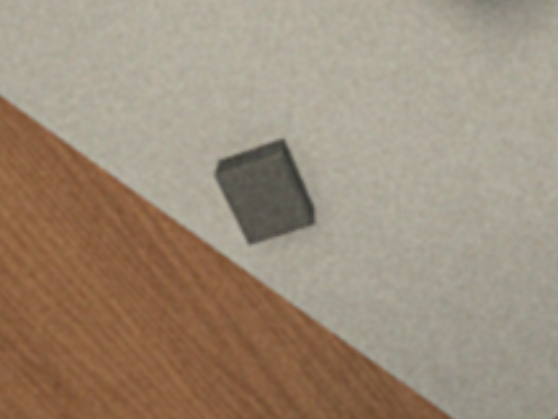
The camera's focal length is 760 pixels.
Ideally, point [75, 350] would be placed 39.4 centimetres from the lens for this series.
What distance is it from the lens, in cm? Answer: 37.8 centimetres
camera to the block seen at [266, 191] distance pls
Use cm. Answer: 31 centimetres
